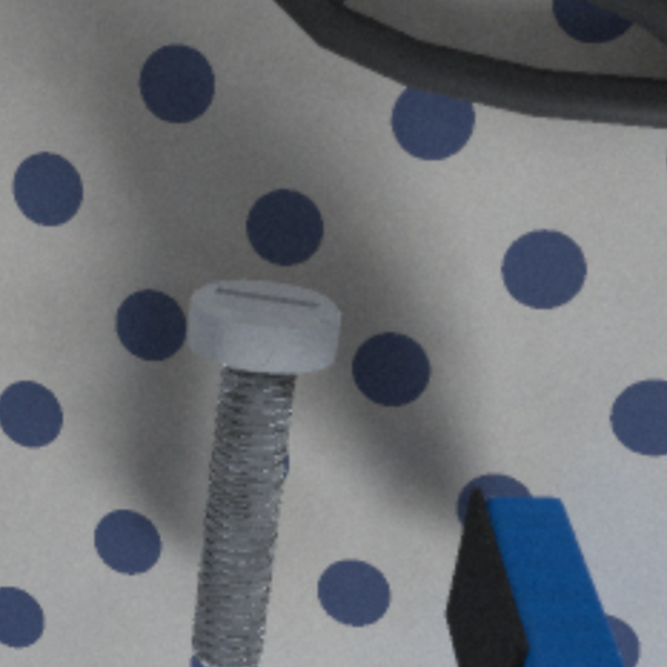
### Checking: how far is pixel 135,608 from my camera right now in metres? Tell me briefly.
0.173 m from the camera.

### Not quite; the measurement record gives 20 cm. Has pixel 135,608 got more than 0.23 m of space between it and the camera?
no

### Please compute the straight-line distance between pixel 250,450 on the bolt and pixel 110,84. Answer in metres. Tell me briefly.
Straight line: 0.06 m.

